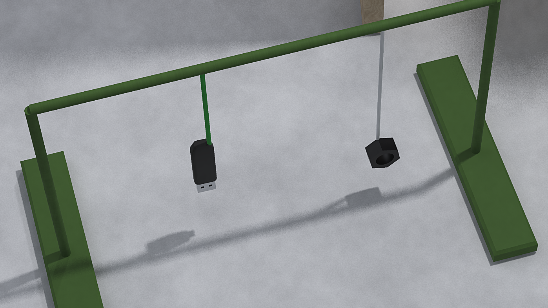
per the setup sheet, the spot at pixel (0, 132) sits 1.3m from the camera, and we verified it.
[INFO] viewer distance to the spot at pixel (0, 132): 1.3m
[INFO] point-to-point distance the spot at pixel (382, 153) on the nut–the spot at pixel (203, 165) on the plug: 0.129m
